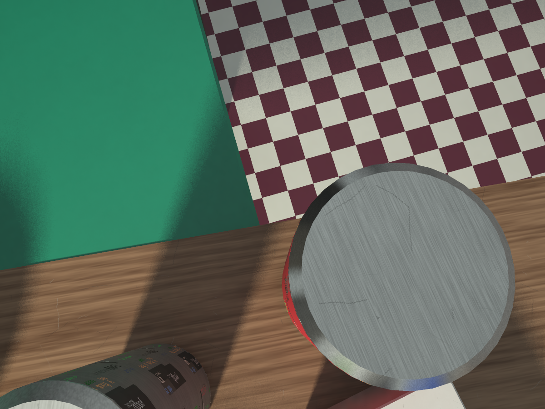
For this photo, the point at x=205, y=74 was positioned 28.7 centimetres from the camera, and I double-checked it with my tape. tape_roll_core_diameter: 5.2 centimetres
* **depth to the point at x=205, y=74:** 28.7 centimetres.
